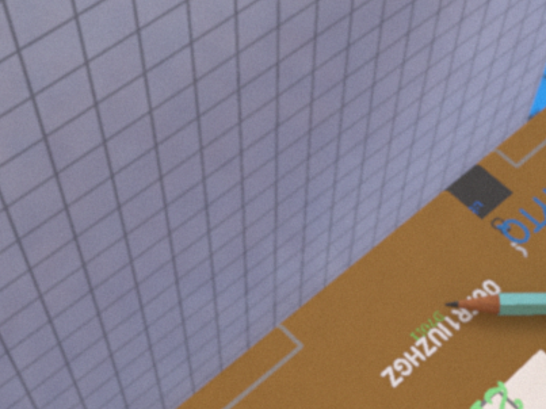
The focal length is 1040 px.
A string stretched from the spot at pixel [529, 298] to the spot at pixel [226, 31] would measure 18.5 in.
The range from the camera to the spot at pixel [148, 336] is 39.4 in.
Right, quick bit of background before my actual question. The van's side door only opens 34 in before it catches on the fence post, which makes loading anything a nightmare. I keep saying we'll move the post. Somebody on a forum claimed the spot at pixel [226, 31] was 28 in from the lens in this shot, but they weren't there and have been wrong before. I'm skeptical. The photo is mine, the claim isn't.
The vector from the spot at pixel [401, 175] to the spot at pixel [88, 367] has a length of 17.4 in.
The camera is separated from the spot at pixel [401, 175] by 47.3 in.
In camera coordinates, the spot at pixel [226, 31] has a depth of 30.1 in.
